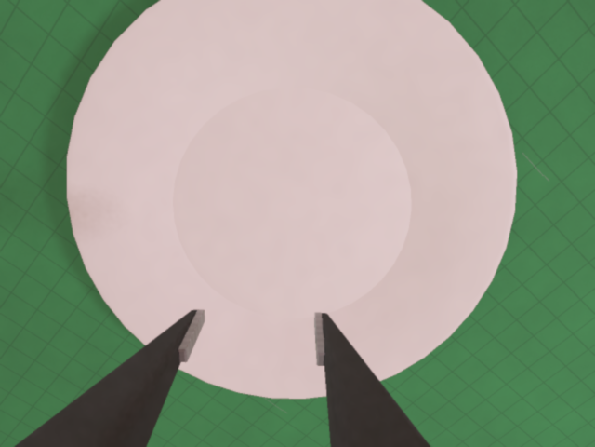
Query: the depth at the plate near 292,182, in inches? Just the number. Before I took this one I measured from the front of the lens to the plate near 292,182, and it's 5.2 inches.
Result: 5.2
